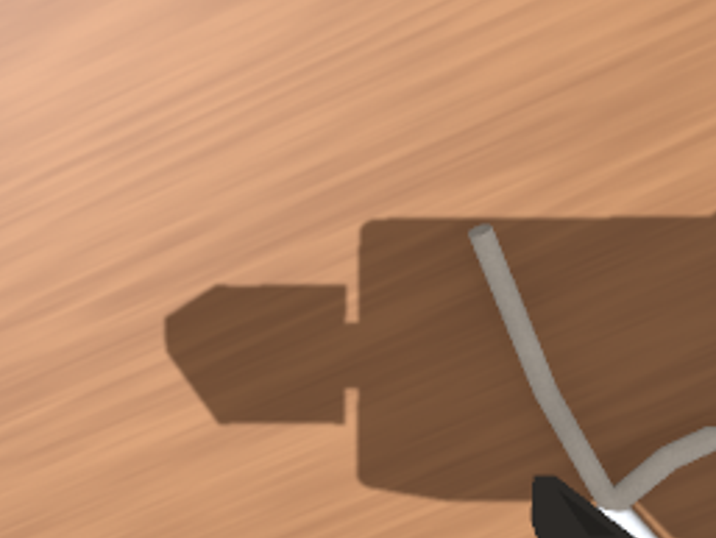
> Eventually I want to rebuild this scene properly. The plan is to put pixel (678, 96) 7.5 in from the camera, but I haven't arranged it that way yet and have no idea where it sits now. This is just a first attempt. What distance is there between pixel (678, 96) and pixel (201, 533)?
5.8 in
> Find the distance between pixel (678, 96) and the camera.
9.3 in
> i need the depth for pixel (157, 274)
9.4 in
